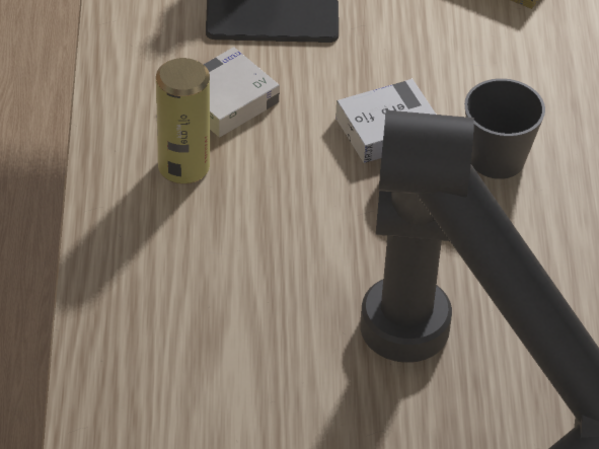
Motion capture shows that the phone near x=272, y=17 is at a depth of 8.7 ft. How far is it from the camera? It's 8.7 ft away.
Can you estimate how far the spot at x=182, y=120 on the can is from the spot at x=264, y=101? Straight line: 0.6 ft.
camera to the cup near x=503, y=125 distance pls 8.3 ft from the camera.
